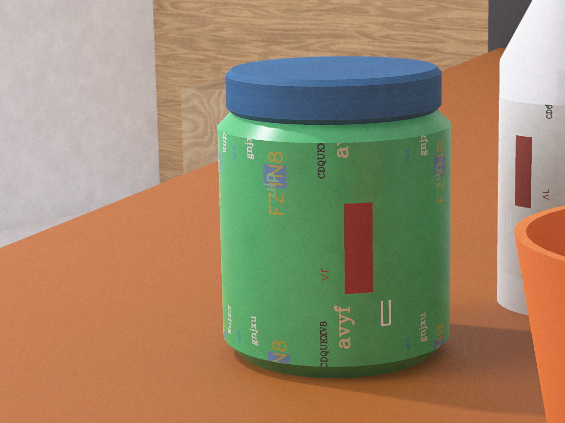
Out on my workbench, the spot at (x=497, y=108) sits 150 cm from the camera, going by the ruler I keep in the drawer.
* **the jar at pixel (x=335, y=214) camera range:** 64 cm
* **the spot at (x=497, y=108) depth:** 150 cm
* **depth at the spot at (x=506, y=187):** 76 cm
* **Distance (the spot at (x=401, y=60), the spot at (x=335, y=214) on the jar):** 10 cm
